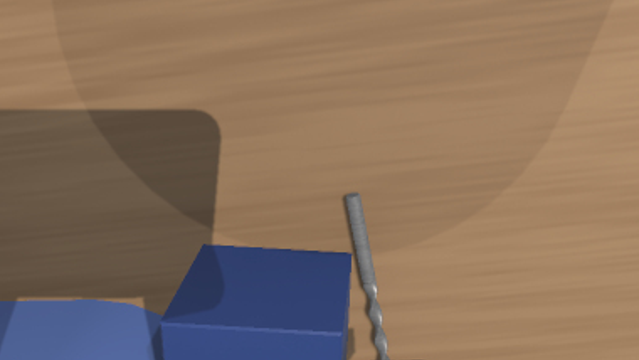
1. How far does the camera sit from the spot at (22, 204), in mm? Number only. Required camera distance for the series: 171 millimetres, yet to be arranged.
145
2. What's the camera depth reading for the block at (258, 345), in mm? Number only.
117
